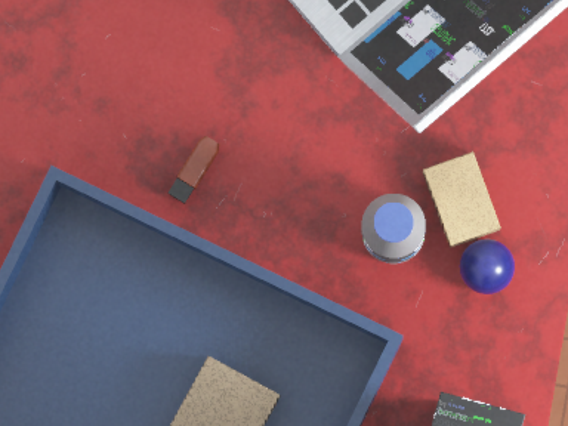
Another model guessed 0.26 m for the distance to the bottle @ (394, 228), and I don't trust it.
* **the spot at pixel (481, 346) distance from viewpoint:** 4.86 m
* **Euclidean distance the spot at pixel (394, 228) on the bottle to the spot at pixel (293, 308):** 0.16 m
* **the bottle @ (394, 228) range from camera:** 4.74 m
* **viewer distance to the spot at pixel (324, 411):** 4.86 m
